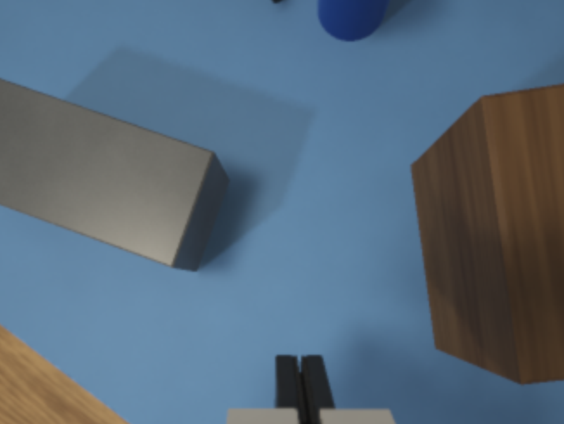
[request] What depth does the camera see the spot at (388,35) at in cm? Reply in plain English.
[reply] 21 centimeters.
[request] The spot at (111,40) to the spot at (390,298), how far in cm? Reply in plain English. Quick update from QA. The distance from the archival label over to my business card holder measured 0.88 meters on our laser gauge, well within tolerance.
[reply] 17.4 centimeters
